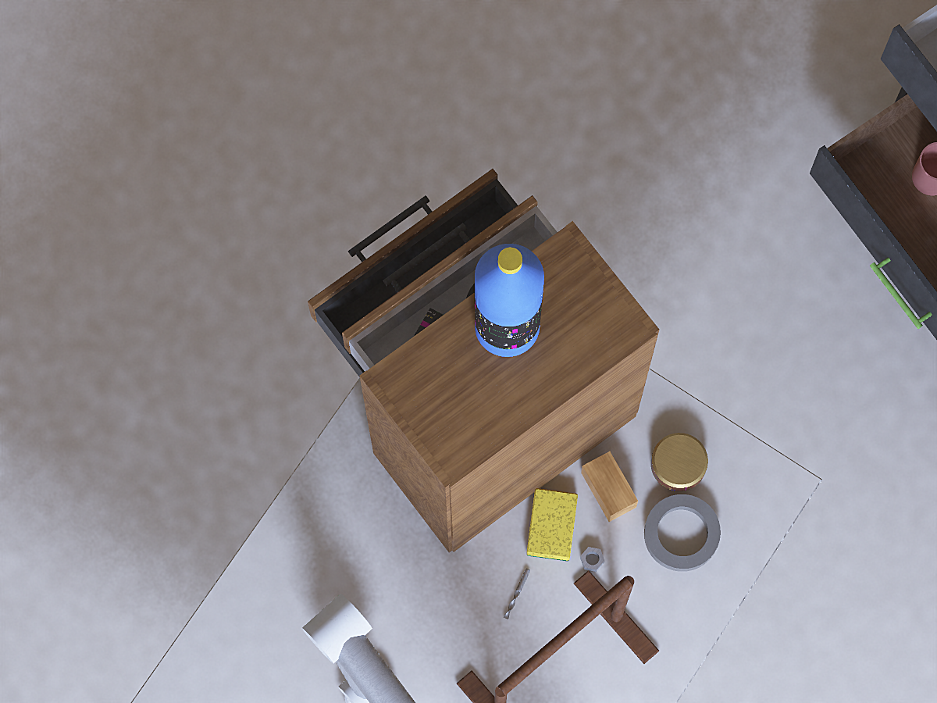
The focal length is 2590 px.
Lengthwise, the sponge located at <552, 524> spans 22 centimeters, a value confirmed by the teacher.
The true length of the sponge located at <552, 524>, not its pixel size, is 22 centimeters.
